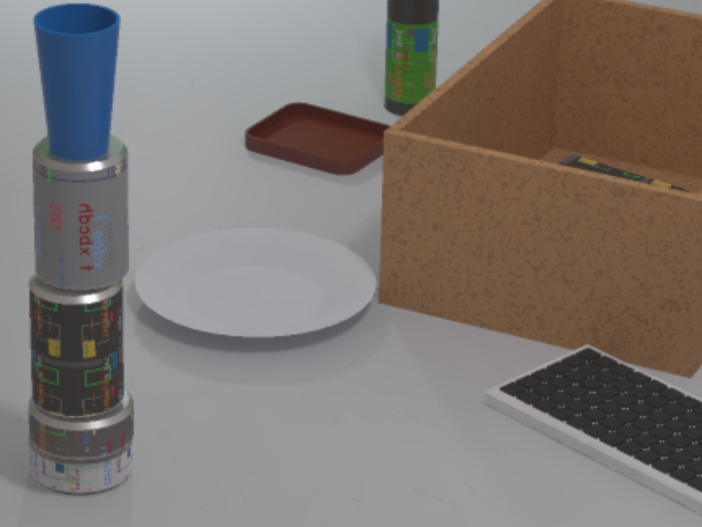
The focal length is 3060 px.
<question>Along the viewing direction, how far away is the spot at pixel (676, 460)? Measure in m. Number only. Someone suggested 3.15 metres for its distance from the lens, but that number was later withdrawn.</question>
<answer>2.51</answer>
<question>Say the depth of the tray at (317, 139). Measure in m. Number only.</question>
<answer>3.1</answer>
